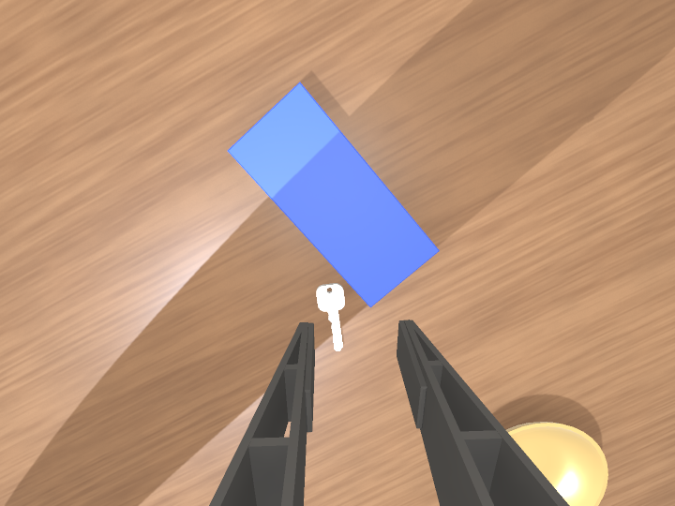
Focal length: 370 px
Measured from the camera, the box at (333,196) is 0.221 m away.
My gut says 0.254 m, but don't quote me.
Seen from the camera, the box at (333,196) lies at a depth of 0.221 m.
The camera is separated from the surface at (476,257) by 0.255 m.
